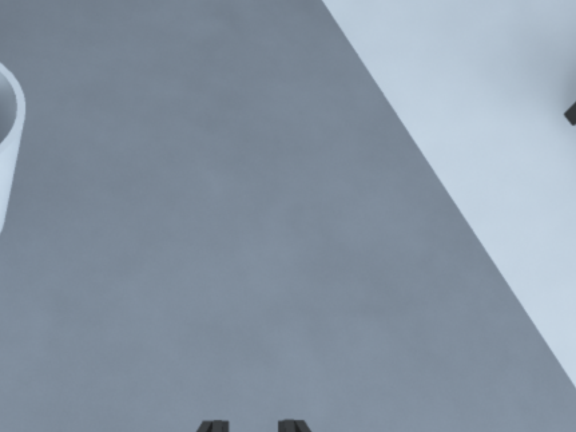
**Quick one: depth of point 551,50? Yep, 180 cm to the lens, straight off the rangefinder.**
180 cm

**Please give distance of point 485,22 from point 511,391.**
160.8 cm

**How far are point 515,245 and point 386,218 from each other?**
106.2 cm

